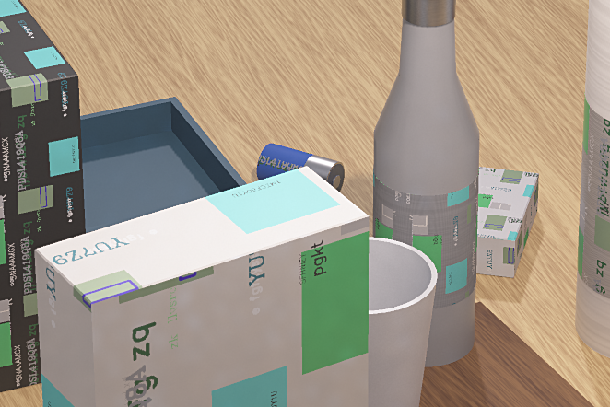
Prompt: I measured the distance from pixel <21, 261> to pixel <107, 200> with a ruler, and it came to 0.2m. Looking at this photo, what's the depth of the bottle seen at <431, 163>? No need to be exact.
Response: approximately 1.6m

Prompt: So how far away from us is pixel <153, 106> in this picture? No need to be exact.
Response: approximately 1.9m

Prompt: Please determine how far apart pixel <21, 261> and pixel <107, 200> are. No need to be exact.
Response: 0.2m

